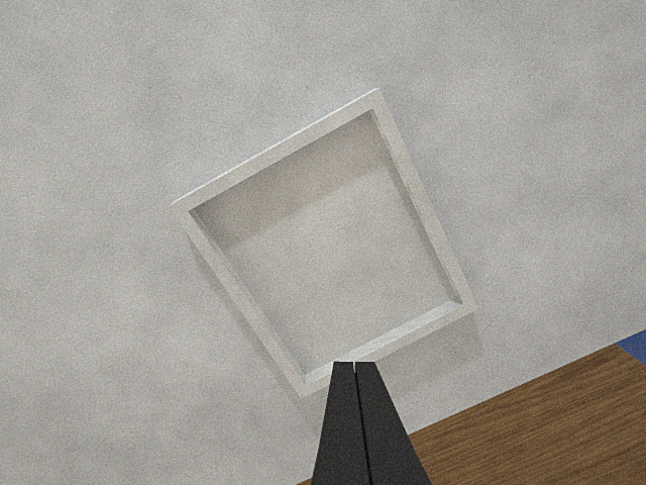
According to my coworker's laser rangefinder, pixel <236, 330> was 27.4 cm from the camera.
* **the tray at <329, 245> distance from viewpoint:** 25.8 cm
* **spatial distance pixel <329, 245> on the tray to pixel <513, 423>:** 140.3 cm
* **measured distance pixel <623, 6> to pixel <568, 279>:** 16.5 cm
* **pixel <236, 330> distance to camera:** 27.4 cm
